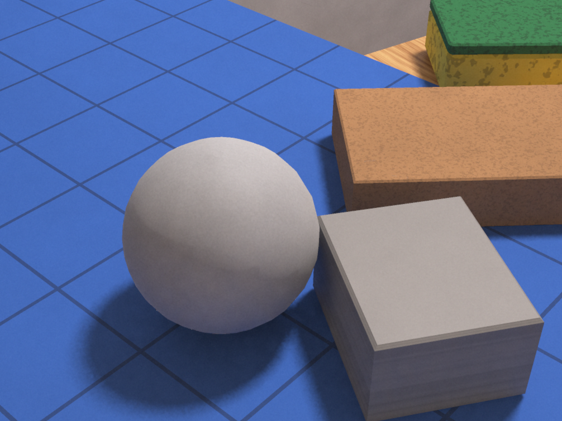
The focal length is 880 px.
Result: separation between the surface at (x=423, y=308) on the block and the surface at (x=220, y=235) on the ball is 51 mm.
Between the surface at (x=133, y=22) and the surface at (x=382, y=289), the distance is 223 mm.
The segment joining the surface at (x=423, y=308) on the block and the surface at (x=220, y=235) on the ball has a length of 51 mm.
